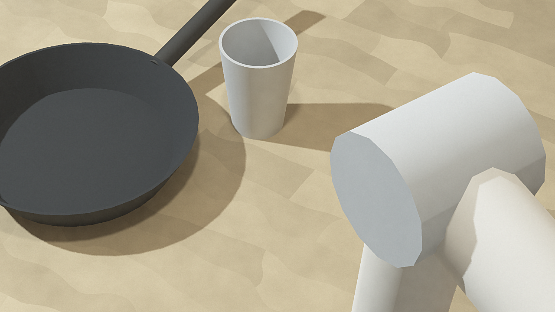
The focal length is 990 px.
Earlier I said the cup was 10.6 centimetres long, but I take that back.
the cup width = 6.7 centimetres
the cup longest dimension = 12.2 centimetres
